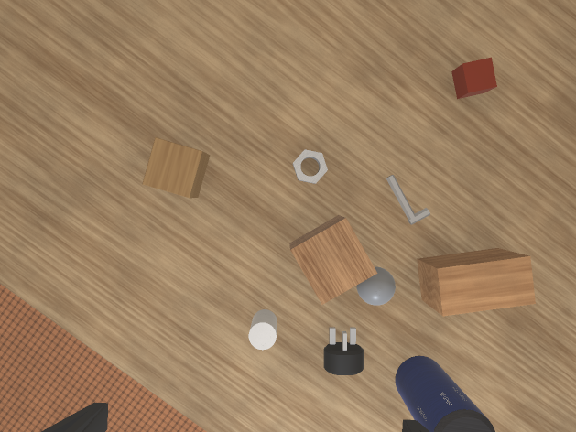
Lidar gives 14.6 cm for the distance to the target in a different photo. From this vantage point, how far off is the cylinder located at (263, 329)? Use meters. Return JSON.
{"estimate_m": 0.45}

